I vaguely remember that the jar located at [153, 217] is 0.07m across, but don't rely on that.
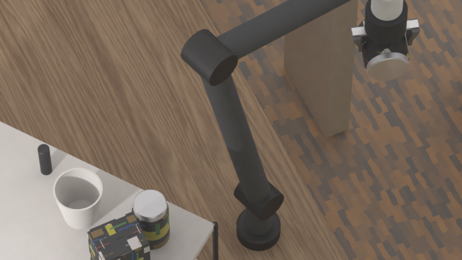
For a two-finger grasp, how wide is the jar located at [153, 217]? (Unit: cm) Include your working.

Distance: about 396.4 cm
Endpoints: (139, 224), (168, 211)
Size in the image = sqrt((168 - 139)^2 + (224 - 211)^2) = 32 px
Focal length: about 2370 px
Physical size = distance * size in the image / focal length = 396.4 * 32 / 2370 = 5.4 cm
